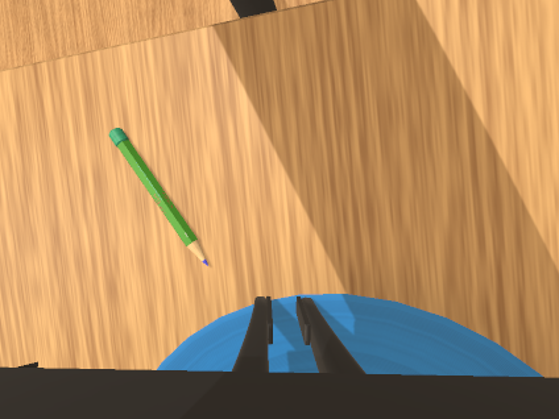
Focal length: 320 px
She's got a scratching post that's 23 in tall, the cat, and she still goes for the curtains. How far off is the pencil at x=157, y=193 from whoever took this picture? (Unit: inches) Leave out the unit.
7
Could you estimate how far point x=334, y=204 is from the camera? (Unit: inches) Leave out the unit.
6
